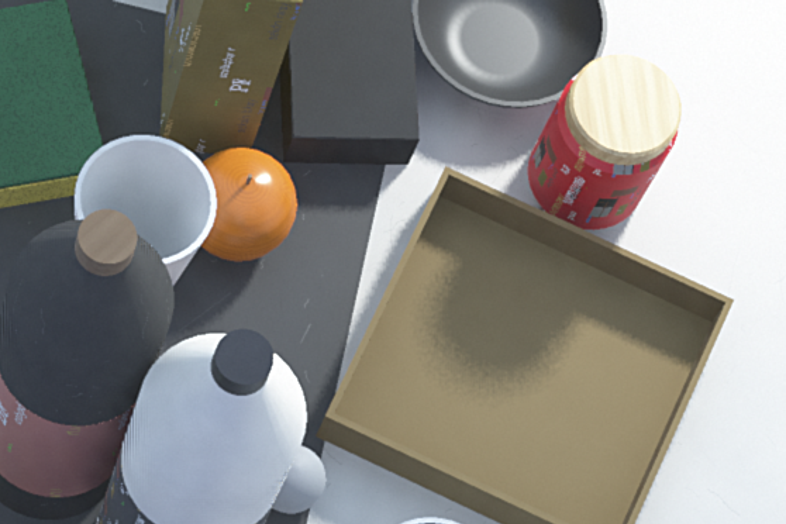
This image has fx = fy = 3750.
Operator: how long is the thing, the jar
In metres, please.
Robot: 0.11 m.
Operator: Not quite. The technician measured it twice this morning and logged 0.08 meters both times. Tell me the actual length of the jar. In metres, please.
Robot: 0.08 m.
